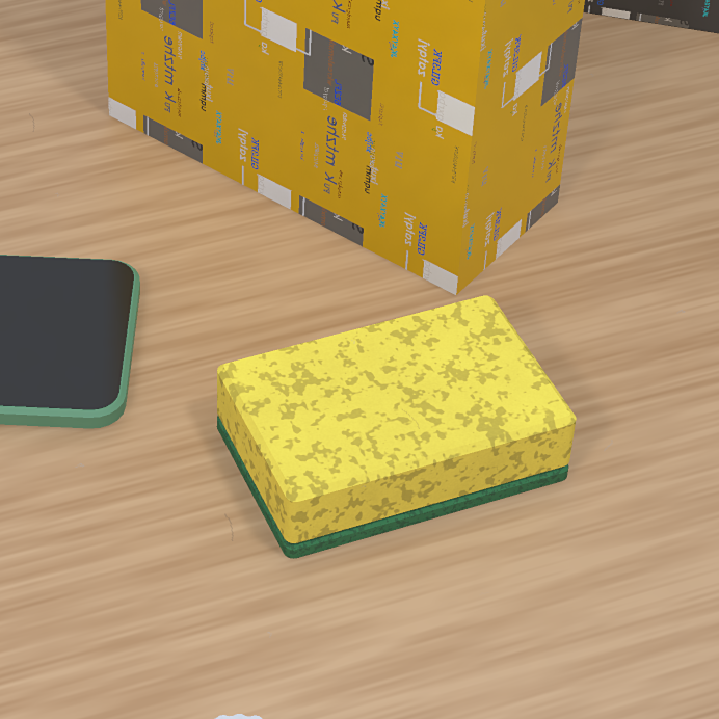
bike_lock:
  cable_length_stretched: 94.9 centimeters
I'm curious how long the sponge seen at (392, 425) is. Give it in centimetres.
Along its longest axis, the sponge seen at (392, 425) measures 10.1 centimeters.

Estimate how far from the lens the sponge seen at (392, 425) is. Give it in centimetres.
The camera sees the sponge seen at (392, 425) at a depth of 70.8 centimeters.

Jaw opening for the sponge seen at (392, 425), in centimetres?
For the sponge seen at (392, 425), the width is 6.7 centimeters.

